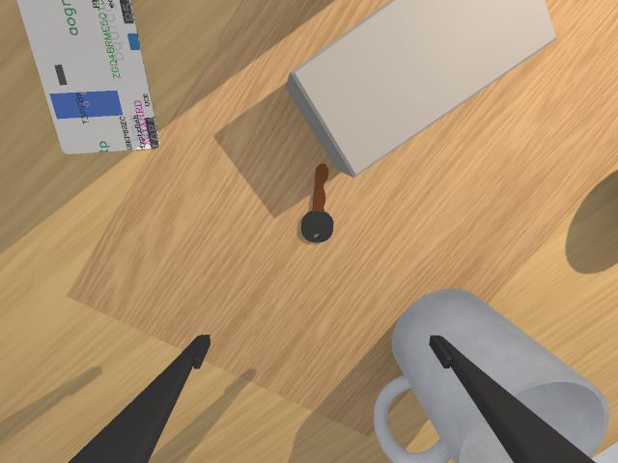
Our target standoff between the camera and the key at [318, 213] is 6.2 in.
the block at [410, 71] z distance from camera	5.6 in
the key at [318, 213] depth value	7.9 in
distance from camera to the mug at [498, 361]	6.4 in
